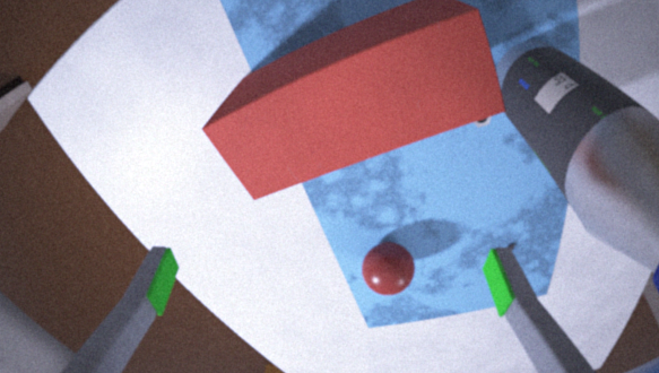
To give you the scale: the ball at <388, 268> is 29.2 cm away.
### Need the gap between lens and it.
29.2 cm

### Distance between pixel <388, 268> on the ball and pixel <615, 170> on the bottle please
21.2 cm

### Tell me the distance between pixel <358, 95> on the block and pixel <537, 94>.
10.5 cm

